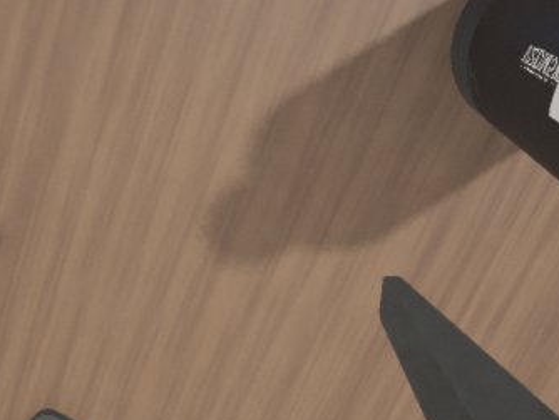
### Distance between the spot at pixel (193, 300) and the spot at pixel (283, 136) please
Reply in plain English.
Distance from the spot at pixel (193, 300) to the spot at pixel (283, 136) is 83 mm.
The segment joining the spot at pixel (193, 300) and the spot at pixel (283, 136) has a length of 83 mm.

